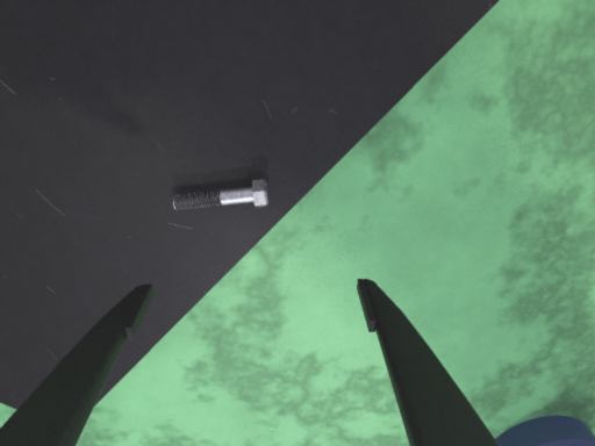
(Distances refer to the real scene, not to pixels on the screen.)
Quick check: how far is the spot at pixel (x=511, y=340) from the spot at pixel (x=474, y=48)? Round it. Measured in 3D, the distance from the spot at pixel (x=511, y=340) to the spot at pixel (x=474, y=48) is 0.19m.
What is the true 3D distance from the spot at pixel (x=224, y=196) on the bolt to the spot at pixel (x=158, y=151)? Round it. A string stretched from the spot at pixel (x=224, y=196) on the bolt to the spot at pixel (x=158, y=151) would measure 0.04m.
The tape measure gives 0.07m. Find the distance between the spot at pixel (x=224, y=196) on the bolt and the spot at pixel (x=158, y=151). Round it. Measured point to point, the spot at pixel (x=224, y=196) on the bolt and the spot at pixel (x=158, y=151) are 0.07m apart.
